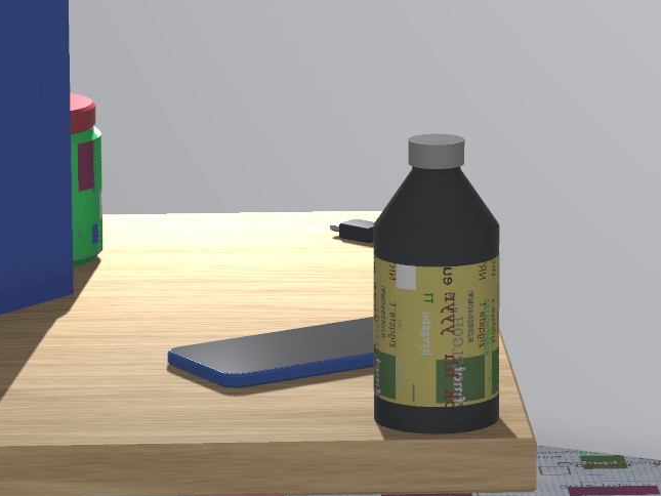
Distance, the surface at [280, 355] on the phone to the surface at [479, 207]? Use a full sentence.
Measured point to point, the surface at [280, 355] on the phone and the surface at [479, 207] are 0.2 metres apart.
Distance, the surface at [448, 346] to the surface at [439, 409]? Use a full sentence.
As the crow flies, the surface at [448, 346] to the surface at [439, 409] is 0.03 metres.
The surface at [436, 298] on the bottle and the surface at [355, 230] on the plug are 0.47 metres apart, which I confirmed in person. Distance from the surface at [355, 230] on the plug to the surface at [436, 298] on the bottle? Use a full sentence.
Measured point to point, the surface at [436, 298] on the bottle and the surface at [355, 230] on the plug are 0.47 metres apart.
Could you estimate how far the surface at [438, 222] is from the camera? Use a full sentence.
The camera sees the surface at [438, 222] at a depth of 2.53 metres.
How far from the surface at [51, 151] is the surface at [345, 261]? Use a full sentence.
From the surface at [345, 261] to the surface at [51, 151] it is 0.22 metres.
